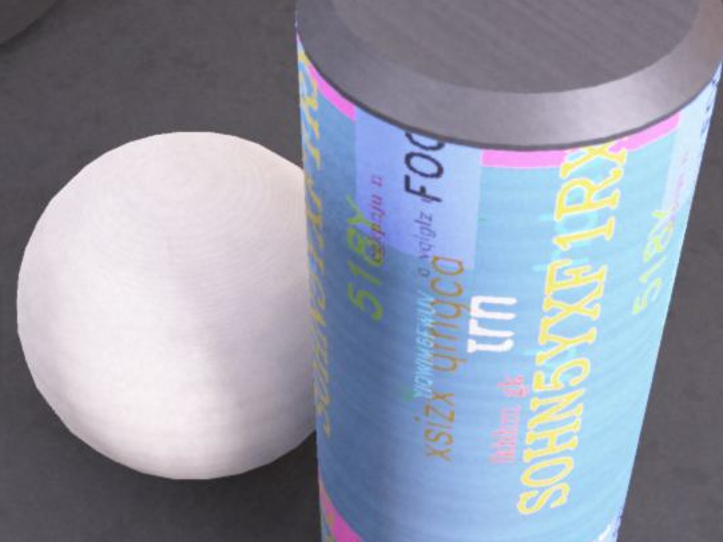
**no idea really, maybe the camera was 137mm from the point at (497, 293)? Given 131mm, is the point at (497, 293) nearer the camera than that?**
No.

